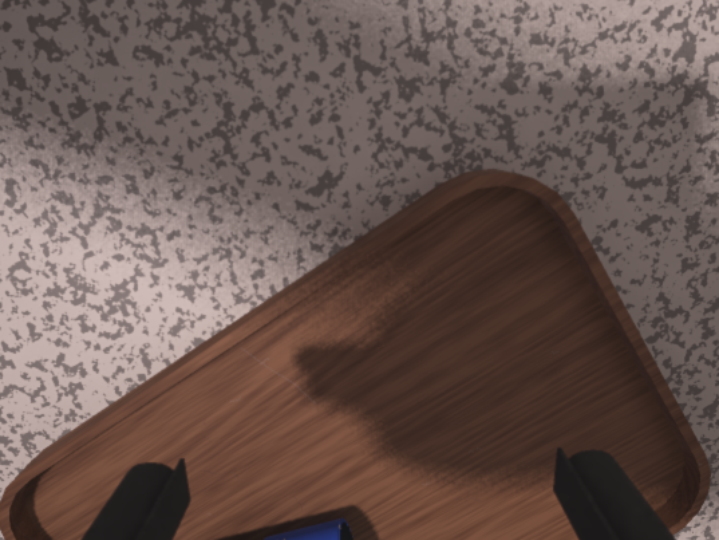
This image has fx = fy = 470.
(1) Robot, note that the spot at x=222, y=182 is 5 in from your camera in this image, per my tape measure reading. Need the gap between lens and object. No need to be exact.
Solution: 5 in.
